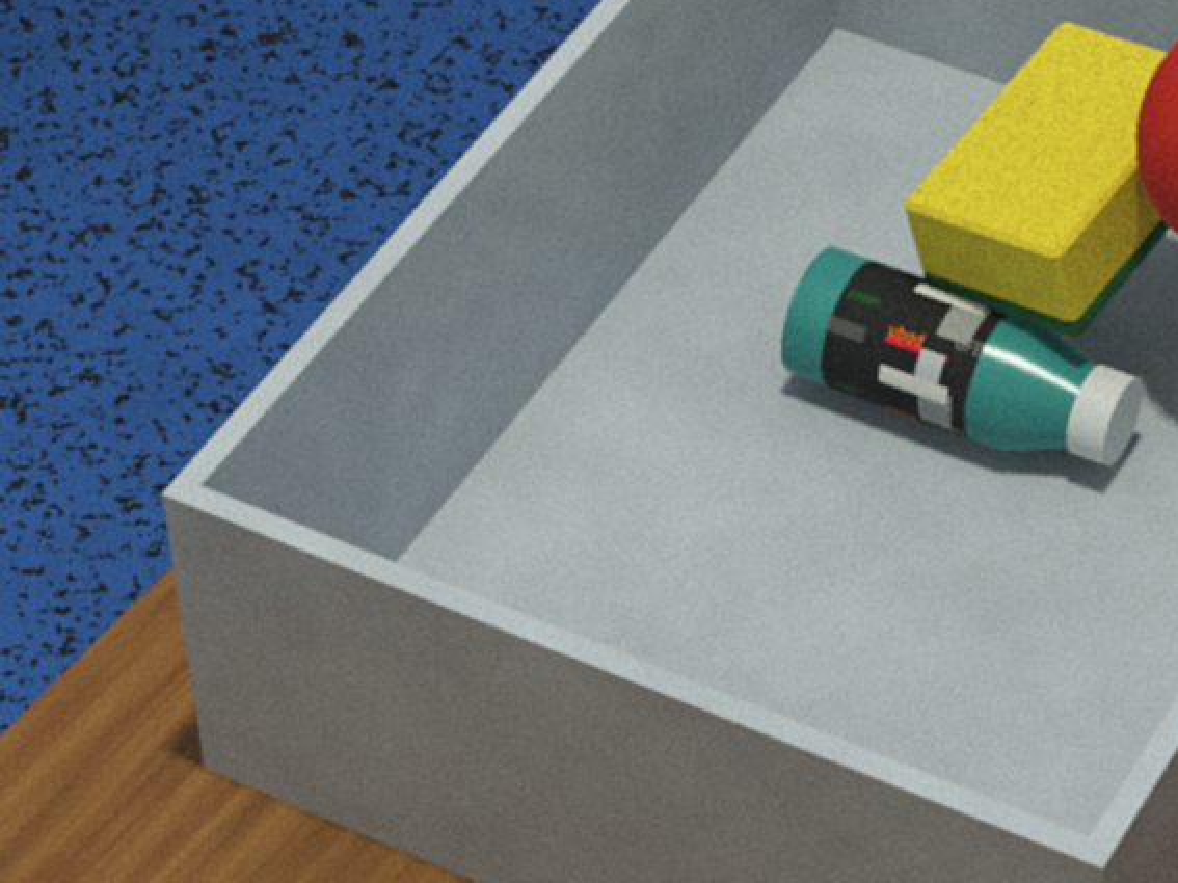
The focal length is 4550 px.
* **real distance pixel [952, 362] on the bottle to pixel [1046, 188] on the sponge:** 0.07 m
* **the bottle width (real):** 0.04 m
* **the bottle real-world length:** 0.12 m
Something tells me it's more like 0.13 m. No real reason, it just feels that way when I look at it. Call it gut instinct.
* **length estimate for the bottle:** 0.12 m
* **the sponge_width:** 0.09 m
